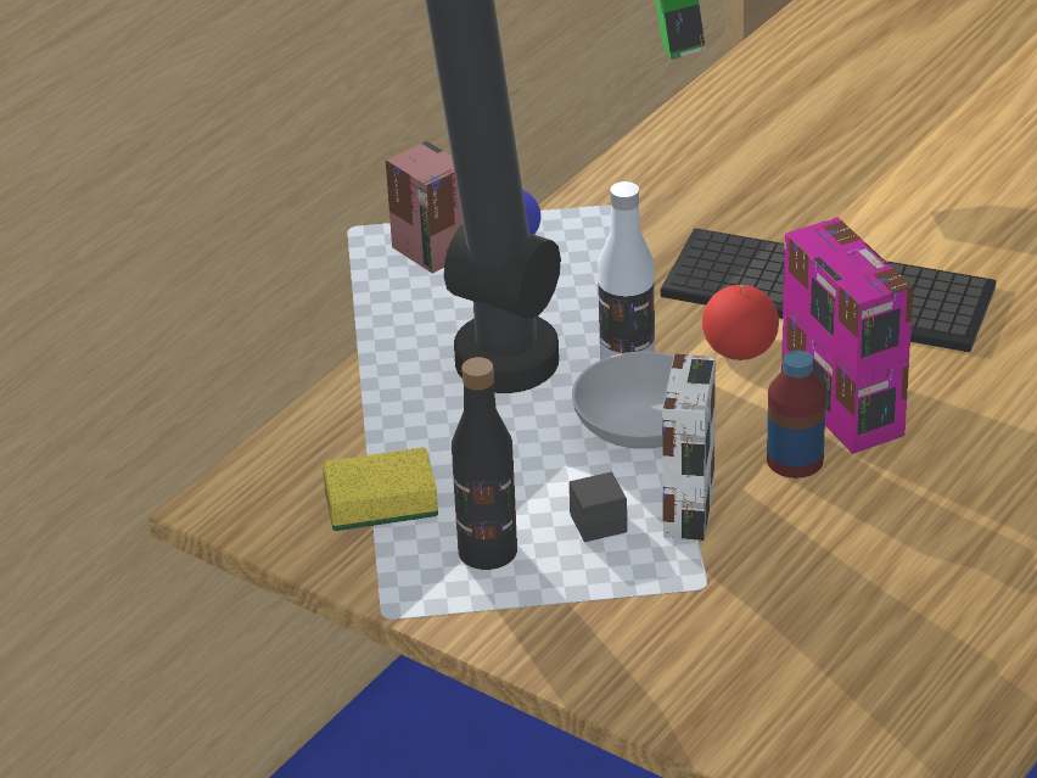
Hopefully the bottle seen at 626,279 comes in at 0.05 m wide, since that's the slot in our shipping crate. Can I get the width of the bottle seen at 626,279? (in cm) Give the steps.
Depth ~ 293.2 cm
Edge pixels: (597, 271), (652, 269)
Size in the image = sqrt((652 - 597)**2 + (271 - 269)**2) = 55 px
Focal length ~ 2760 px
Actual size = depth * size in the image / focal length = 293.2 * 55 / 2760 = 5.8 cm
